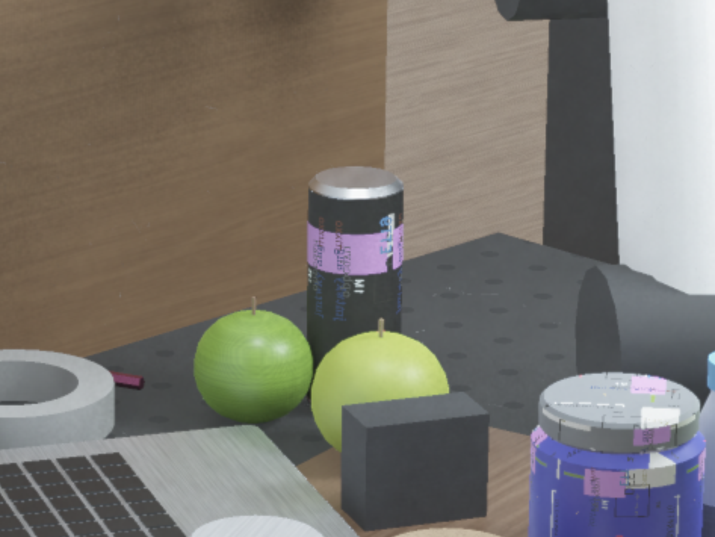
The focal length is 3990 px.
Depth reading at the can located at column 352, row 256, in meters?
2.21 m

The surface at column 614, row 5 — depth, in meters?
2 m

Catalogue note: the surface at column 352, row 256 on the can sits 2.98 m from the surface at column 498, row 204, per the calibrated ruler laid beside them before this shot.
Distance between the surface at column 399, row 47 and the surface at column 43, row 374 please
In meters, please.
3.73 m

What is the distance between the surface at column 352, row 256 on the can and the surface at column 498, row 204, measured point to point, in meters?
2.98 m

